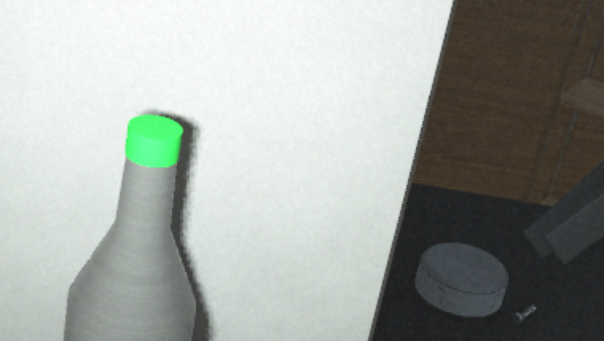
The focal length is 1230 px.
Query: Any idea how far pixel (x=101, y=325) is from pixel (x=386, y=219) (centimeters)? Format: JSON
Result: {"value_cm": 18}
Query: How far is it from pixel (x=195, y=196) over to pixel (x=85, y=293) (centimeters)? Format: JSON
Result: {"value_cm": 9}
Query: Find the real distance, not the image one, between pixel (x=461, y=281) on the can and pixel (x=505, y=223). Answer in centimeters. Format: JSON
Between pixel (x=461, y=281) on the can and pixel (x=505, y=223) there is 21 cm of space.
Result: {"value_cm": 21}
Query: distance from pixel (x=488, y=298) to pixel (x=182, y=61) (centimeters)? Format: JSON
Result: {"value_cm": 51}
